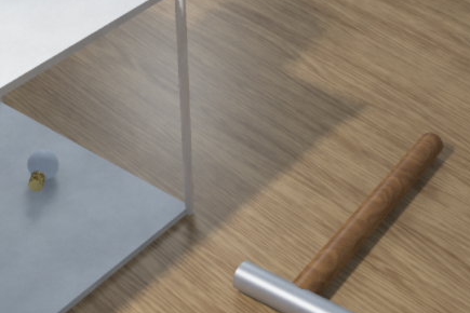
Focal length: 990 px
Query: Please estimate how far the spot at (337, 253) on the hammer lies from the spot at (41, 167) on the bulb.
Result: approx. 11.5 inches
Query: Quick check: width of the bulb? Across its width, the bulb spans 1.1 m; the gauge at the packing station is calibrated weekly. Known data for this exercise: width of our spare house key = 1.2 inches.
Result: I think there's been a mix-up: it looks like 1.1 inches, not 1.1 m.
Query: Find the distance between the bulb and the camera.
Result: approx. 36.5 inches
